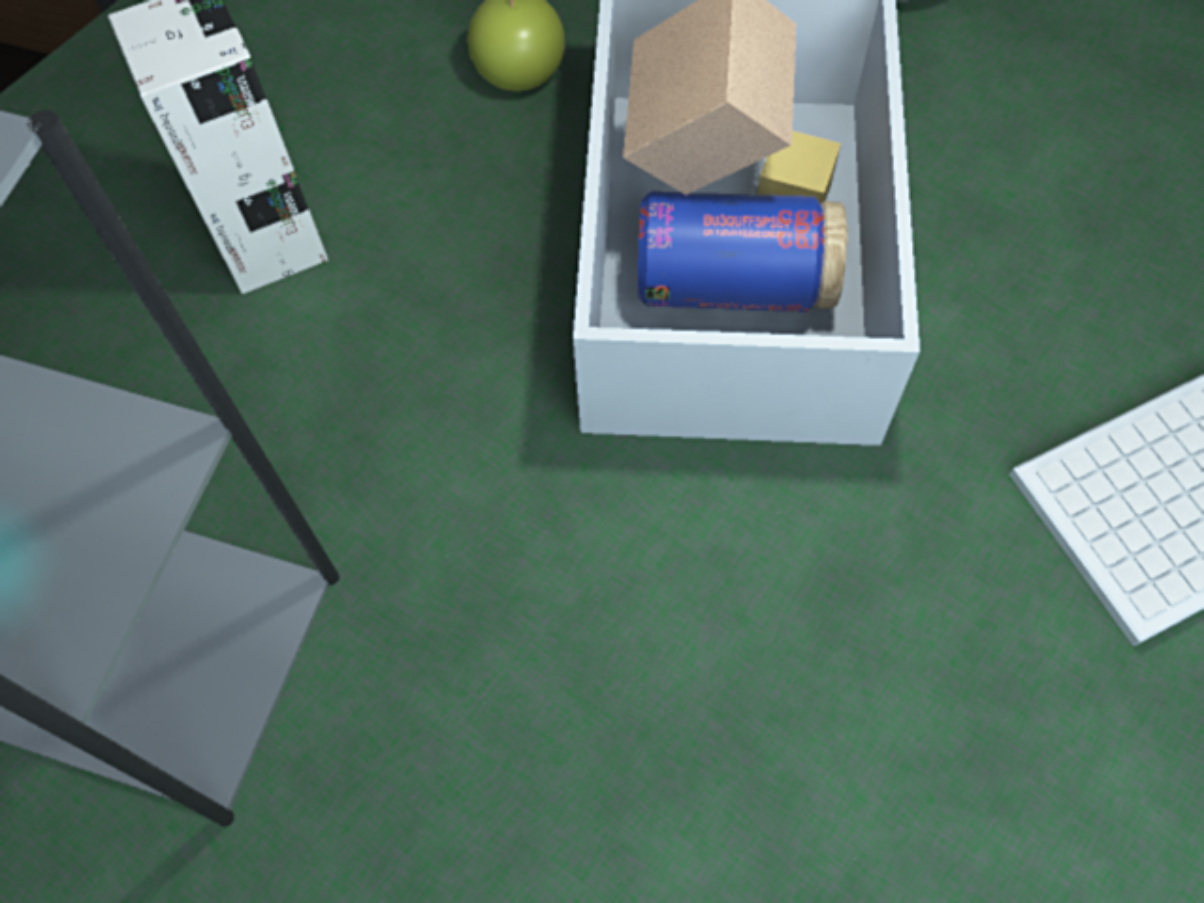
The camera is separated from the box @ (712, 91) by 72 centimetres.
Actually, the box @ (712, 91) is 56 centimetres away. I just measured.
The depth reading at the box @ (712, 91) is 56 centimetres.
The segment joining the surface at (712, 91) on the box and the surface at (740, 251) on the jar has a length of 9 centimetres.
